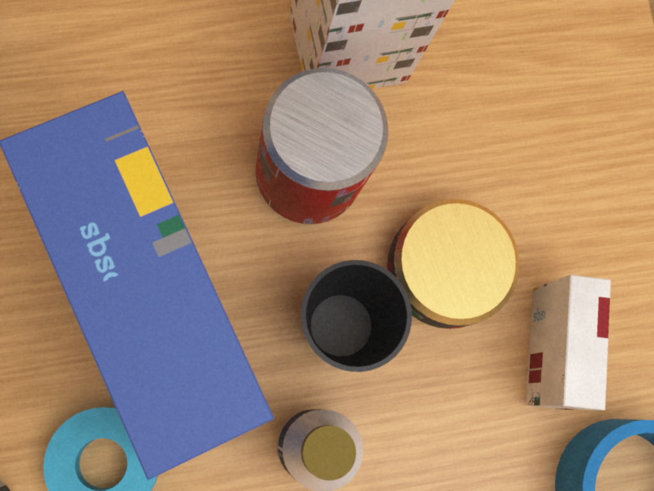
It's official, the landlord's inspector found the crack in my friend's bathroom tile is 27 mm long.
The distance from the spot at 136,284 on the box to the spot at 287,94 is 167 mm.
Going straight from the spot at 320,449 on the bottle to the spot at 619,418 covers 240 mm.
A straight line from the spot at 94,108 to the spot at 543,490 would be 393 mm long.
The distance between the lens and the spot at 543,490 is 619 mm.
